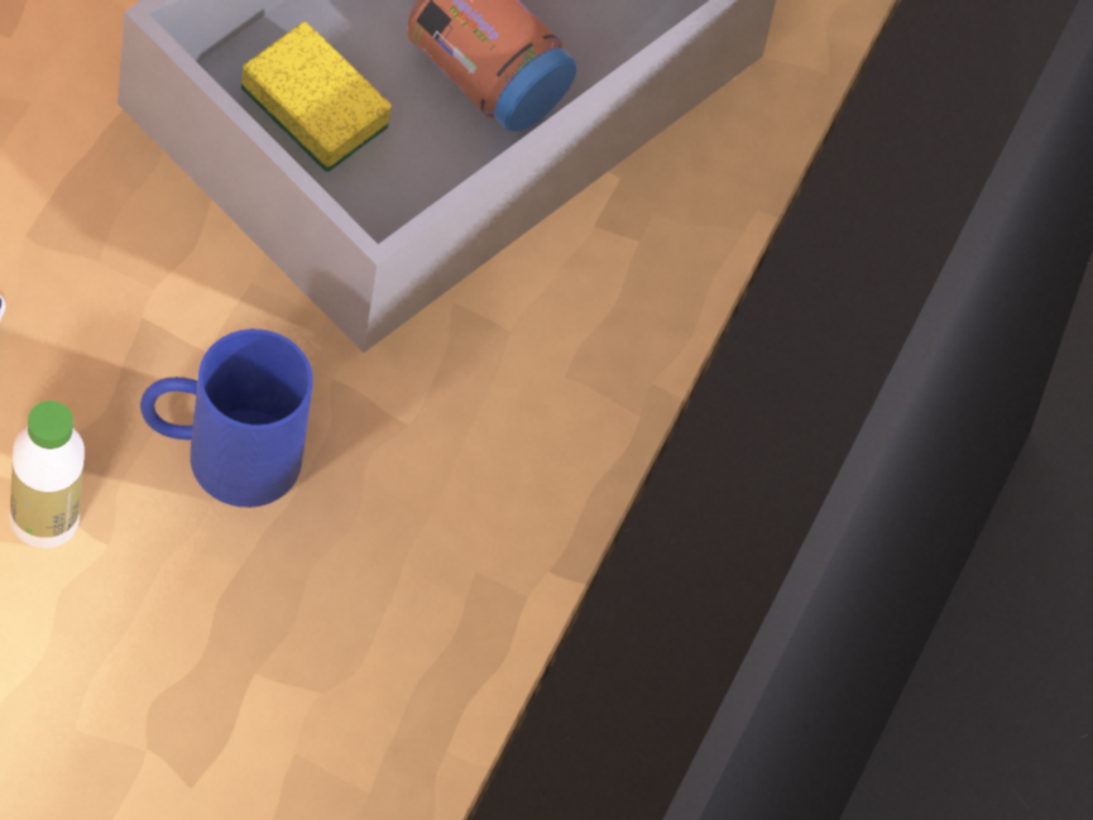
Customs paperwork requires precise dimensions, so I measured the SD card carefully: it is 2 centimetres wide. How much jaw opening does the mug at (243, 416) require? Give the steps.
Distance from the camera ≈ 439.6 cm
Opposite edges: (190, 463), (307, 362)
Apparent span = √((307 − 190)² + (463 − 362)²) = 155 px
Focal length ≈ 6530 px
Physical span = distance from the camera × apparent span ÷ focal length = 439.6 × 155 ÷ 6530 = 10.4 cm
